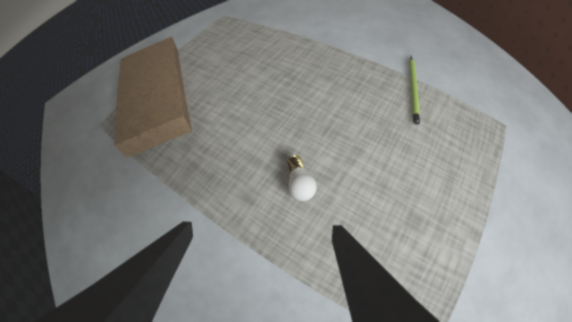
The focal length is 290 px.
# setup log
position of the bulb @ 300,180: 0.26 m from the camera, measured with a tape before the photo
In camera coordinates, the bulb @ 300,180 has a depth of 0.26 m.
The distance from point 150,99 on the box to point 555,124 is 0.578 m.
